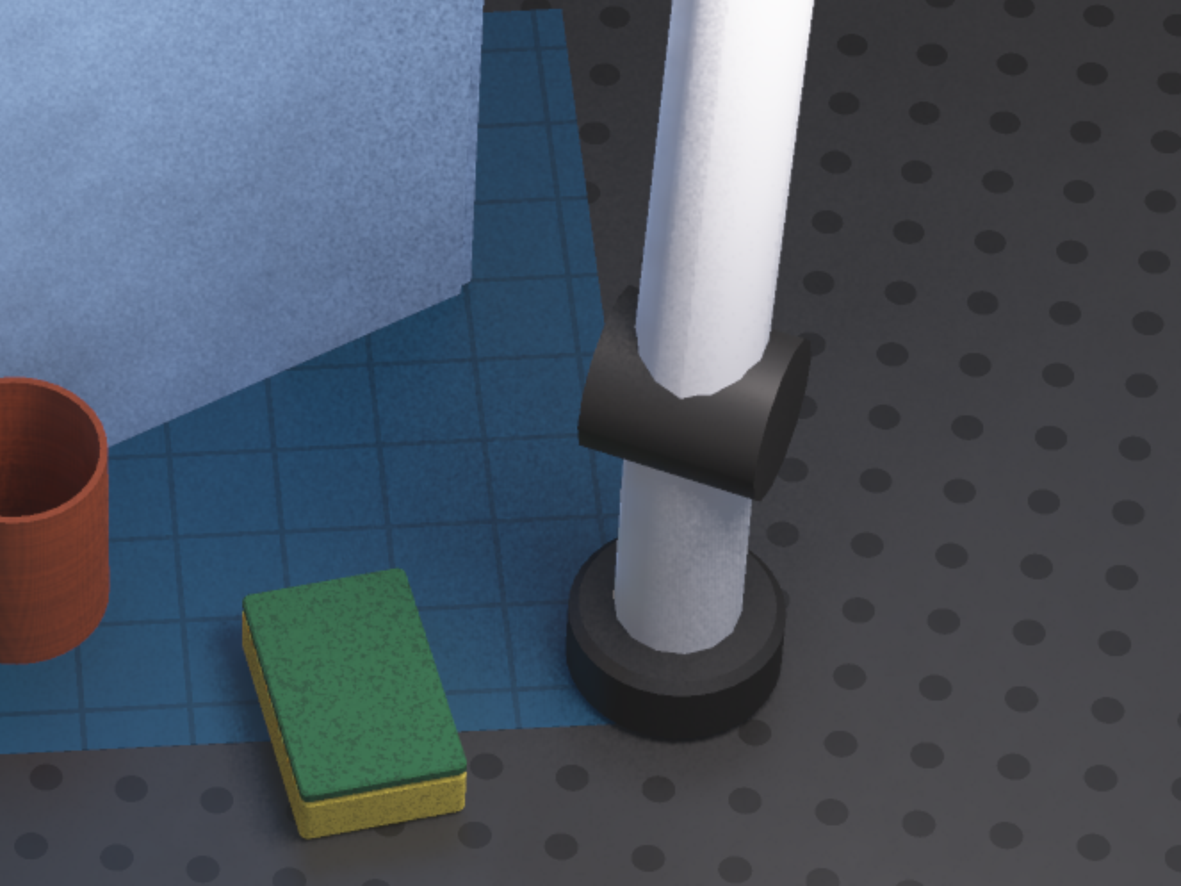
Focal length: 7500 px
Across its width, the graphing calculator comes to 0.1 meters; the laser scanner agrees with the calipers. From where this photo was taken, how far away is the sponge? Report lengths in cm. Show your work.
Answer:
Real size: about 7.1 cm
Opposite edges: (267, 728), (439, 676)
Size in pixels = sqrt((439 - 267)^2 + (728 - 676)^2) = 180 px
Distance = focal length * real size / size in pixels = 7500 * 7.1 / 180 = 295.8 cm
